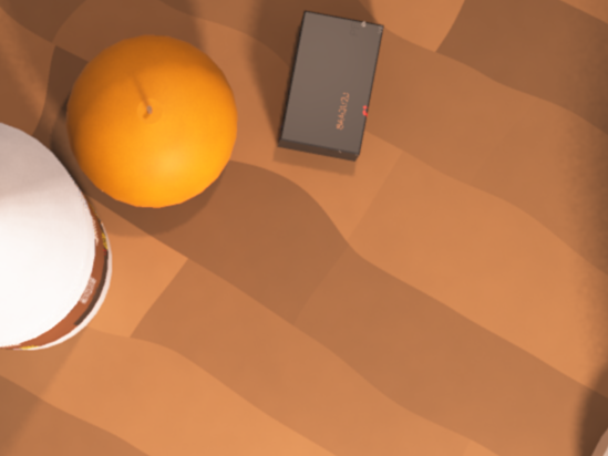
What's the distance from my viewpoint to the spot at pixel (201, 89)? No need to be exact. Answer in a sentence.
The camera is 95 cm from the spot at pixel (201, 89).
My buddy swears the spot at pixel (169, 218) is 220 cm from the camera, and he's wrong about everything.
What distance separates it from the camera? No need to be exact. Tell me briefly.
Approximately 102 cm.
